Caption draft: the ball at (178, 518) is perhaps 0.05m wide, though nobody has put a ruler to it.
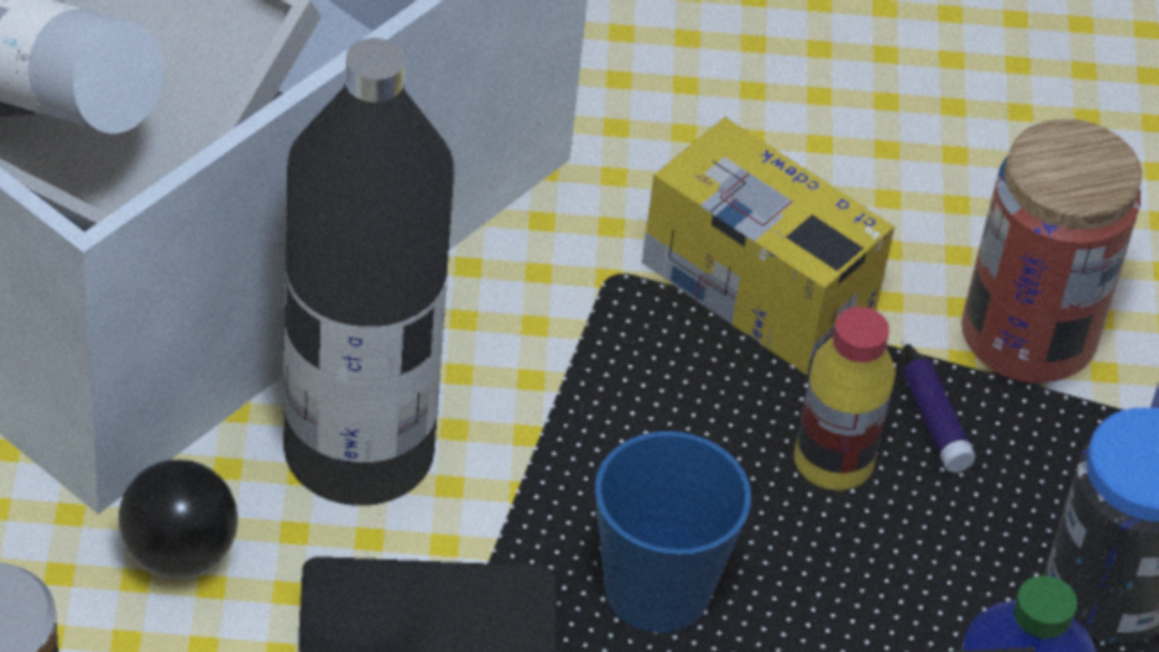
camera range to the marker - 1.98m
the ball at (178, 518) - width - 0.06m
